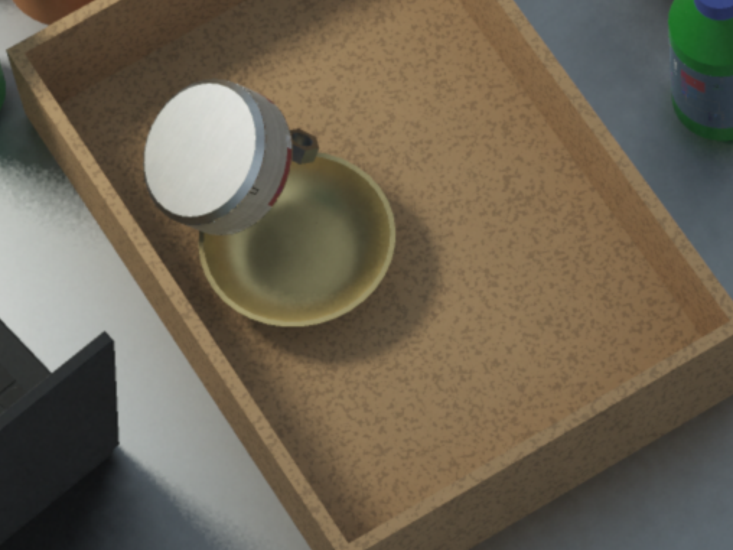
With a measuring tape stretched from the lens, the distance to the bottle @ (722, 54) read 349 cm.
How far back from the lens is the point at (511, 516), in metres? Approximately 3.45 metres.
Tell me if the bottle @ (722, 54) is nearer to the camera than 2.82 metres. No.
